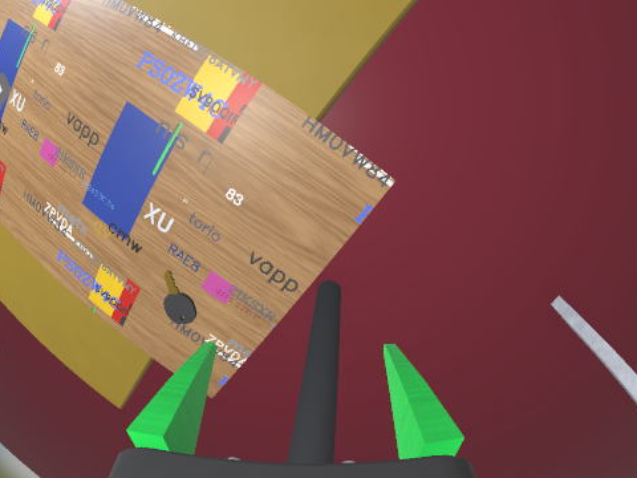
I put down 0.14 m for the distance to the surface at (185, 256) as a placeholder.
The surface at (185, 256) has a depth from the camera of 0.247 m.
